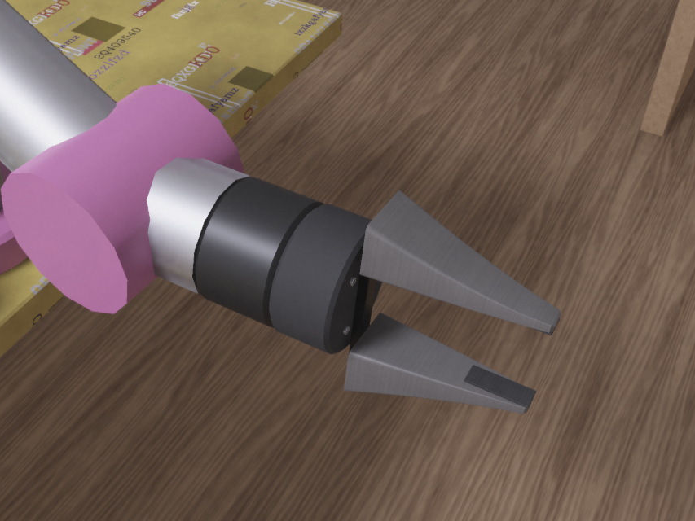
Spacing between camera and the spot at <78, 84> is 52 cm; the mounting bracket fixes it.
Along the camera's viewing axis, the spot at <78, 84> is 52 cm out.
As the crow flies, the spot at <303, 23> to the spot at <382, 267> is 63.3 cm.
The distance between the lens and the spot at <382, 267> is 43.9 cm.
